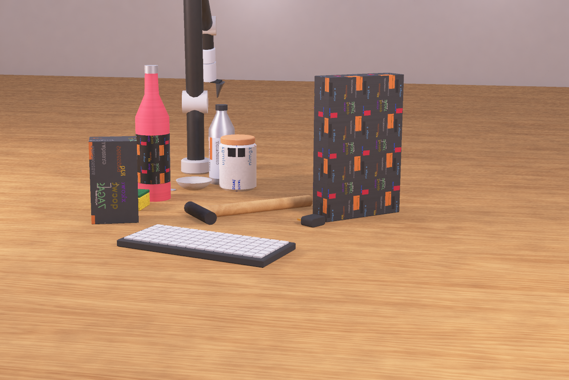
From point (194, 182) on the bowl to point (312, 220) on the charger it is 0.49 m.
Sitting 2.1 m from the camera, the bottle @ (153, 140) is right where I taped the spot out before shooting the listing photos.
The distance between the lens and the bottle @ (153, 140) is 2.1 m.
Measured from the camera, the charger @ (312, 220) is 1.89 m away.
